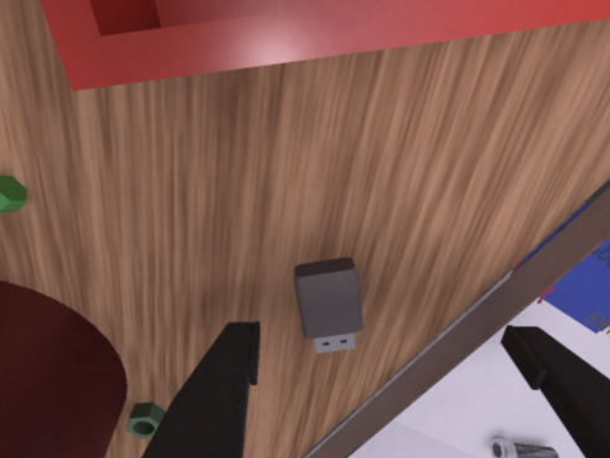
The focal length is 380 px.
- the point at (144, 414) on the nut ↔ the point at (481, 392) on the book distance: 0.13 meters
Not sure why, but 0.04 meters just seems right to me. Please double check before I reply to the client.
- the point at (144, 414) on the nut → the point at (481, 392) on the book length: 0.13 meters
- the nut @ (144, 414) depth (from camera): 0.15 meters
